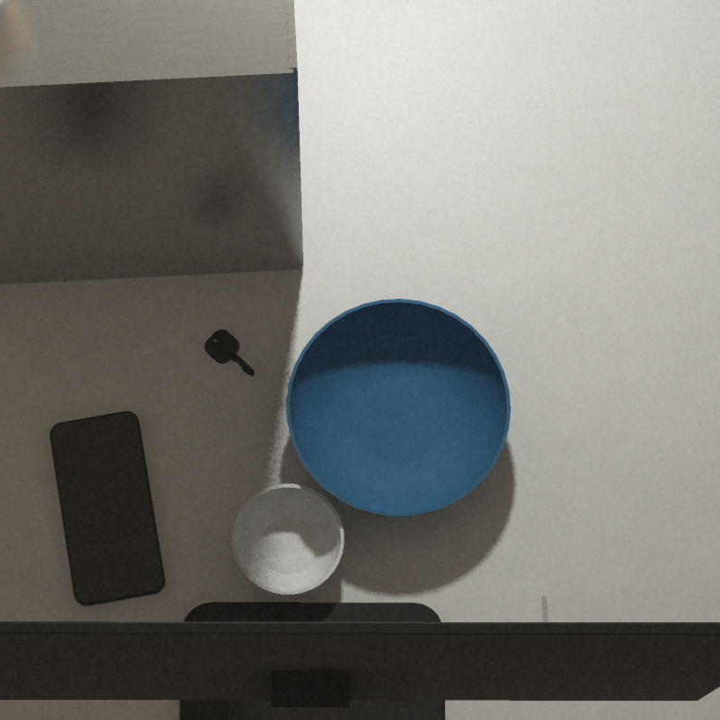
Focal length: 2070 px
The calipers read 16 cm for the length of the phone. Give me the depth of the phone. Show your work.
Physical span ≈ 16.0 cm (as stated)
Opposite edges: (91, 417), (121, 599)
Span in pixels = √((121 − 91)² + (599 − 417)²) = 184 px
Depth = focal length × physical span / span in pixels = 2070 × 16.0 / 184 = 180.0 cm
